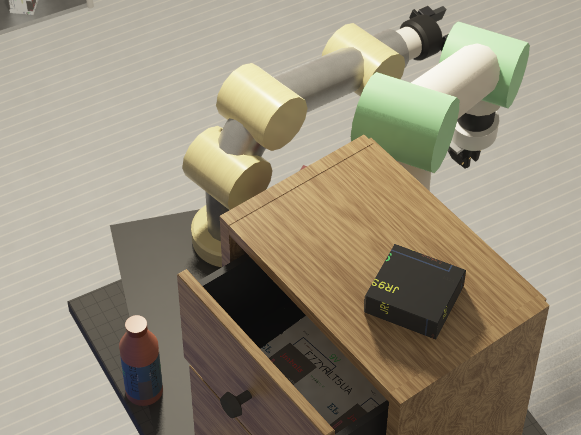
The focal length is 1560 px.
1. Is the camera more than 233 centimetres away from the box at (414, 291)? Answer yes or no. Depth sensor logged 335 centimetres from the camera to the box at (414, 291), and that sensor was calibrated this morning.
Yes.
